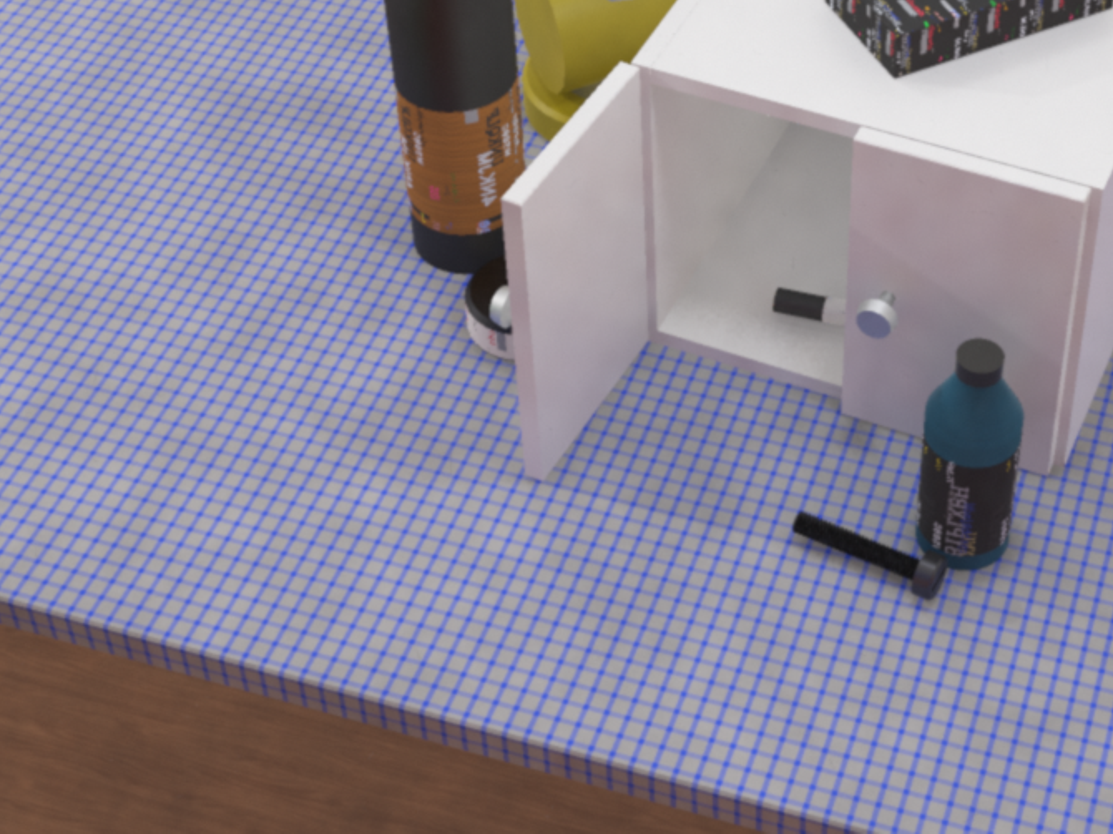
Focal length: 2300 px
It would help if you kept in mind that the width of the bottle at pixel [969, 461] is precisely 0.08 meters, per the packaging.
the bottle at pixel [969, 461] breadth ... 0.08 meters
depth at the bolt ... 1.97 meters
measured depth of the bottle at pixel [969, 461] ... 1.9 meters
